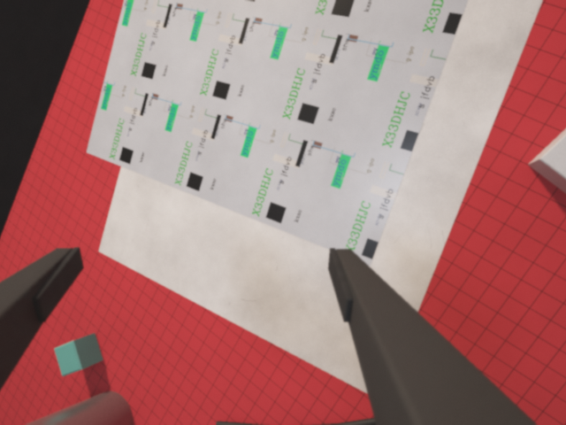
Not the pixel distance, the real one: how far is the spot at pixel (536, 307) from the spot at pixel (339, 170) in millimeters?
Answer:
~156 mm.
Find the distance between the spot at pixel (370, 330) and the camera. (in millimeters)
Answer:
~109 mm.
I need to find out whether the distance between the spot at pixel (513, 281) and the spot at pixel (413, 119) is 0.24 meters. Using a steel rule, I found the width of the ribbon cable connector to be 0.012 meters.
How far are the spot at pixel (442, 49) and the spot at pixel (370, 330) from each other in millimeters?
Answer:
~238 mm.
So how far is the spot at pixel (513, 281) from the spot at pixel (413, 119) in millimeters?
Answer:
~125 mm.
